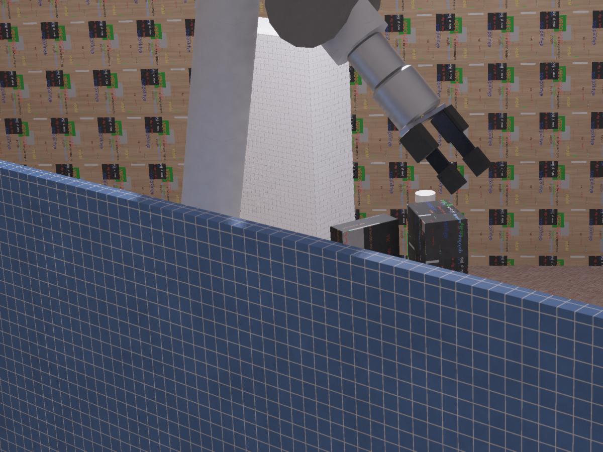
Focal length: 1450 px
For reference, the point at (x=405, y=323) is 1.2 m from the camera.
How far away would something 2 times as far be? 2.4 m
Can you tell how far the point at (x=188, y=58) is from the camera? approx. 4.33 m
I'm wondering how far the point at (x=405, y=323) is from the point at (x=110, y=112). approx. 3.32 m
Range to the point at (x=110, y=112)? approx. 4.42 m
